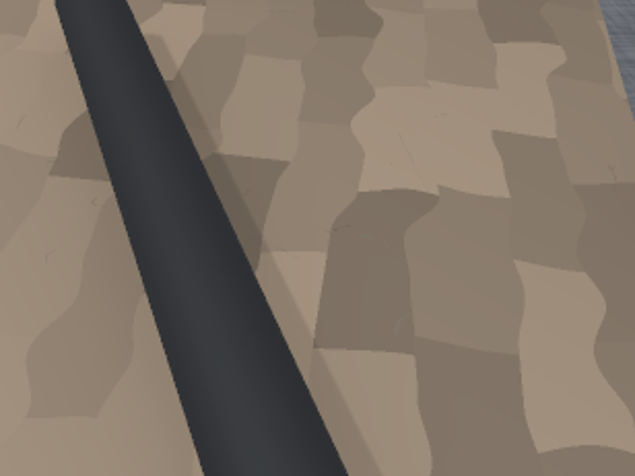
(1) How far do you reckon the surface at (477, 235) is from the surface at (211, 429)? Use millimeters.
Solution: 123
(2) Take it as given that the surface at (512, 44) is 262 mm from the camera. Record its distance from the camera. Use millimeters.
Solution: 262
